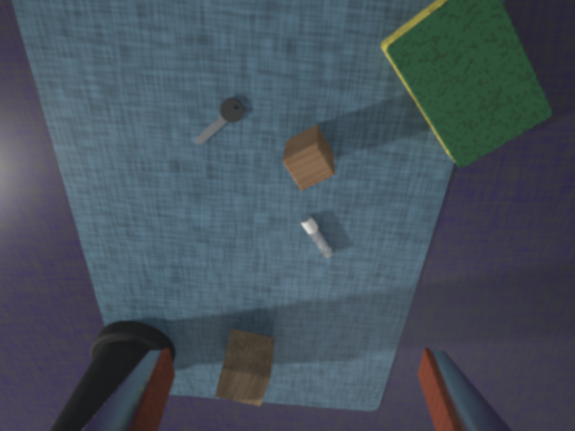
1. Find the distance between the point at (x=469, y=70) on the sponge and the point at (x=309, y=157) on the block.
It comes to 4.5 inches.
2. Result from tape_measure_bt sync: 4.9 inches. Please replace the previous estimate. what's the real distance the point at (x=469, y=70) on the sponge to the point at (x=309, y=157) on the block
I'll go with the given 4.9 inches.
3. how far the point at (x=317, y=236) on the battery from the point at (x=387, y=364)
Straight line: 8.6 inches.
